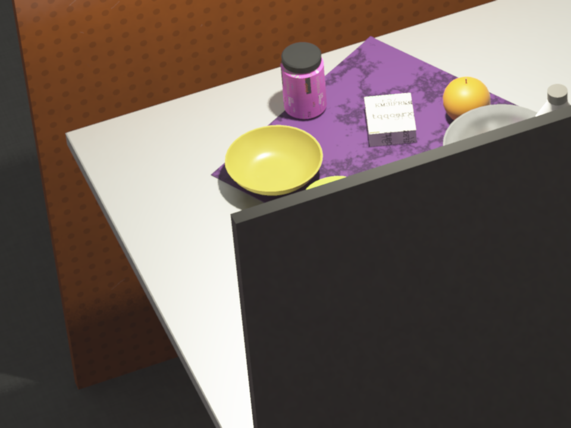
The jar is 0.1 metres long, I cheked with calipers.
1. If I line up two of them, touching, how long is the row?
0.2 metres
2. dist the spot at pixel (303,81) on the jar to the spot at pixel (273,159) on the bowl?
0.11 metres
